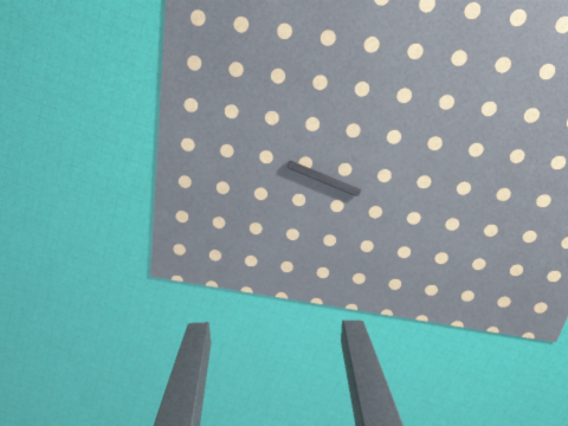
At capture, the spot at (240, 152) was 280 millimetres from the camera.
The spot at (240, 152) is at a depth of 280 millimetres.
